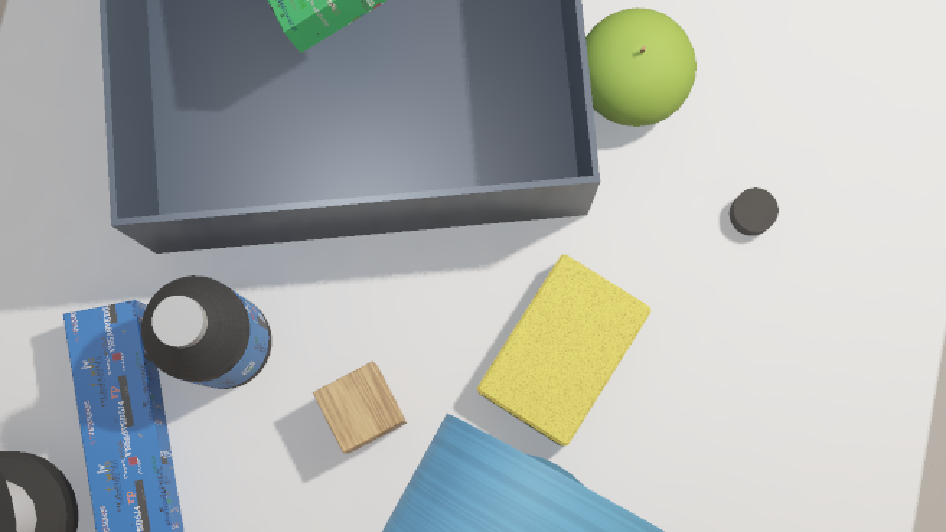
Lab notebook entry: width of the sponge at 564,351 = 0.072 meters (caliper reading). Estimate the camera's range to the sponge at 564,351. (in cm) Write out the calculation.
True size = 7.2 cm (from the question)
Edge pixels: (518, 321), (608, 378)
Size in the image = √((608 - 518)² + (378 - 321)²) = 107 px
Focal length ≈ 1440 px
Depth = focal length × true size / size in the image = 1440 × 7.2 / 107 = 96.9 cm
